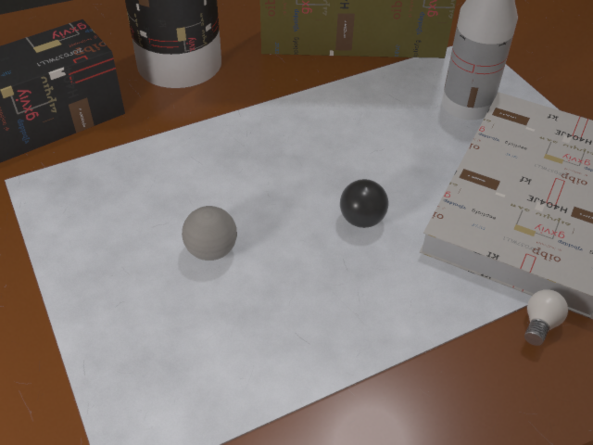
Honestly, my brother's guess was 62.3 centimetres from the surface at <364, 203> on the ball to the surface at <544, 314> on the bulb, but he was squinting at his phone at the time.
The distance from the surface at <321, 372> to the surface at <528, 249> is 18.6 centimetres.
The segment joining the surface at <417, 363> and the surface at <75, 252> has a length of 28 centimetres.
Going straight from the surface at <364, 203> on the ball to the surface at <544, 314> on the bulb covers 15.7 centimetres.
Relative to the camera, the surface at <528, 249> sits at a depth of 54.5 centimetres.
